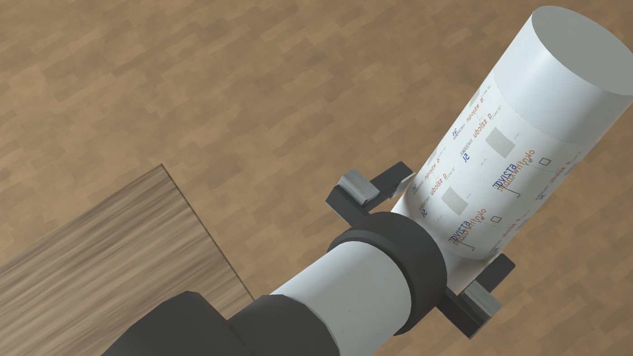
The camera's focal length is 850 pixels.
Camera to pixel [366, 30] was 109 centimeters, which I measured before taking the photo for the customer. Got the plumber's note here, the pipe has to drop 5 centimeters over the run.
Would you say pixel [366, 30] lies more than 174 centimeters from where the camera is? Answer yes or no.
no

